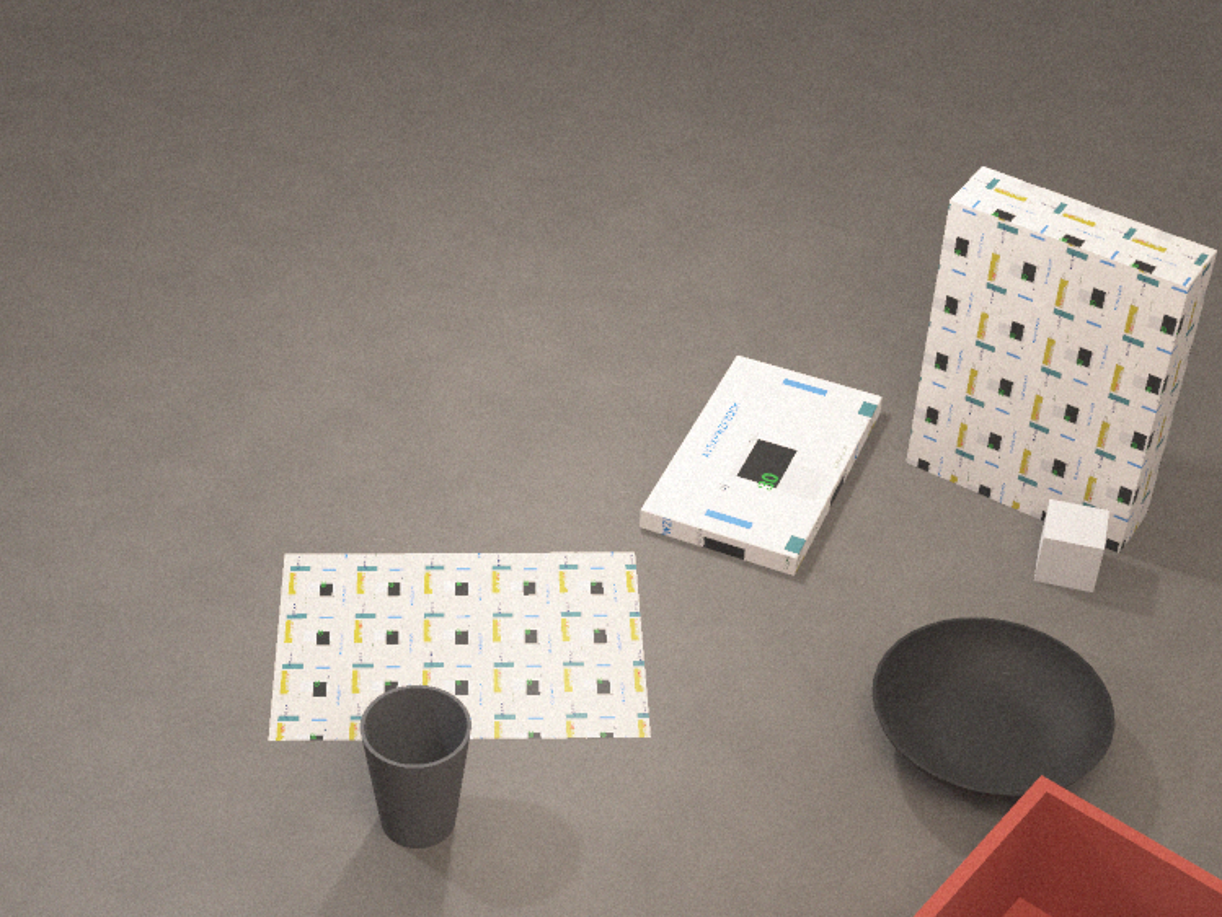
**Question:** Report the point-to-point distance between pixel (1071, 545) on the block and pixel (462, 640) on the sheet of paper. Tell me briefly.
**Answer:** That's roughly 51cm.

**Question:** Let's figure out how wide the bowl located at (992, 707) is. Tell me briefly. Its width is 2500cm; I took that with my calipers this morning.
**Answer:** That 2500cm doesn't fit this picture. I'd estimate 18cm.

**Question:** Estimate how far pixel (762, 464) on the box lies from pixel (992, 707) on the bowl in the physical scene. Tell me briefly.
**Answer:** roughly 32cm

